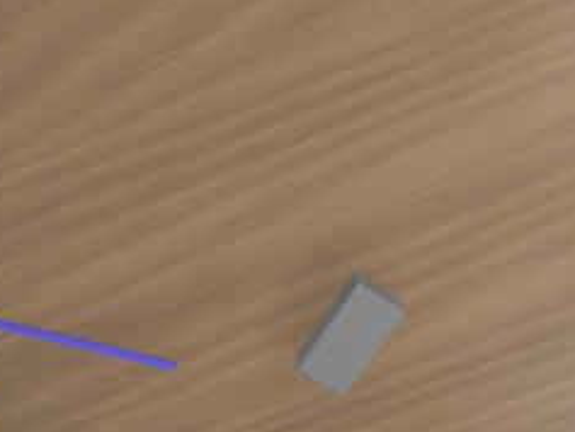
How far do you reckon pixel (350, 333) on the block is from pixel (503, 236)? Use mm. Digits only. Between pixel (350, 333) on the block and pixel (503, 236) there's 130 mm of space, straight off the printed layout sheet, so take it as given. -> 130
